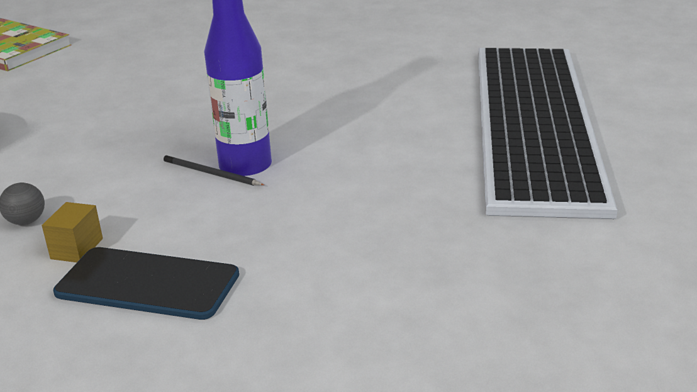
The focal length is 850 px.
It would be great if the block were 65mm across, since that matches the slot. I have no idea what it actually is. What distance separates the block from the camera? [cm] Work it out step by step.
Physical size ≈ 5.1 cm
Edges: (45, 238), (99, 225)
Size in pixels = sqrt((99 - 45)^2 + (238 - 225)^2) = 56 px
Distance = focal length * physical size / size in pixels = 850 * 5.1 / 56 = 77.4 cm
